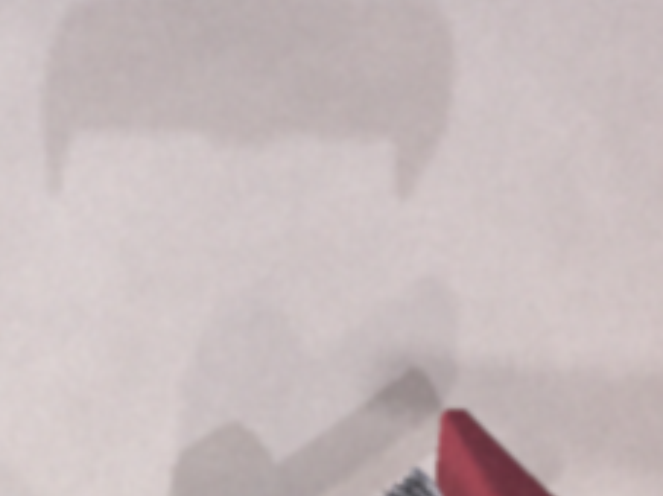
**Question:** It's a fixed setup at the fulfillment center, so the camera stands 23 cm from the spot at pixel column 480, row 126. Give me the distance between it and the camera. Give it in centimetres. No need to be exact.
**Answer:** Depth: 23 cm.

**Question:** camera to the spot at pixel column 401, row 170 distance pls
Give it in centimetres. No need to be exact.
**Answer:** Depth: 22 cm.

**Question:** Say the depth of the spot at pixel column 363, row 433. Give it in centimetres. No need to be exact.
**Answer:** That's 19 cm.

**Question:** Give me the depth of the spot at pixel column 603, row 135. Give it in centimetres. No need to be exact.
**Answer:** The depth is 23 cm.

